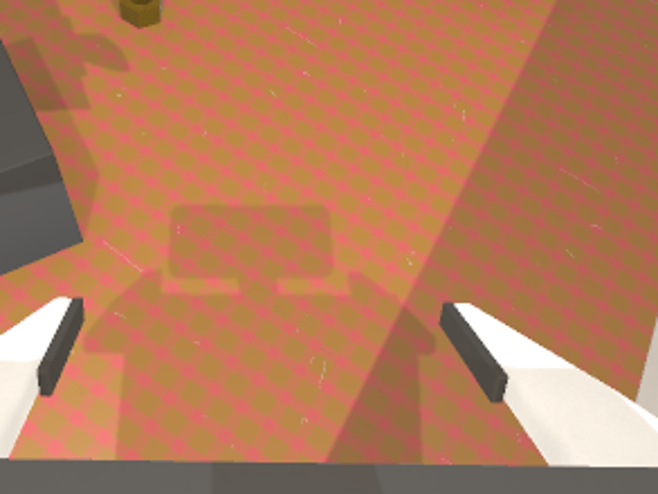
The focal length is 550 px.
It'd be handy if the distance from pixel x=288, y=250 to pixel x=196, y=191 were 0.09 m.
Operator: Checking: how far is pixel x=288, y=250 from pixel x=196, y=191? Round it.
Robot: 0.06 m
